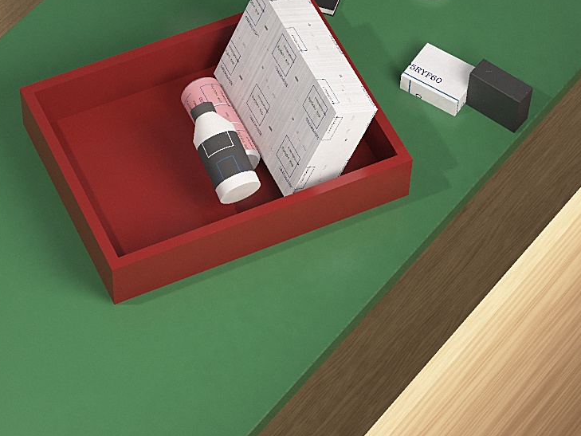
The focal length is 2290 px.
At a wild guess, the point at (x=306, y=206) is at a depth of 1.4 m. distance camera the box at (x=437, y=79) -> roughly 3 m
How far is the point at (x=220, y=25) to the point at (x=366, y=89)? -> roughly 0.2 m
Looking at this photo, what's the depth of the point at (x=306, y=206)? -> roughly 2.8 m
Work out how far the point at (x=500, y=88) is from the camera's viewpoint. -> roughly 2.9 m
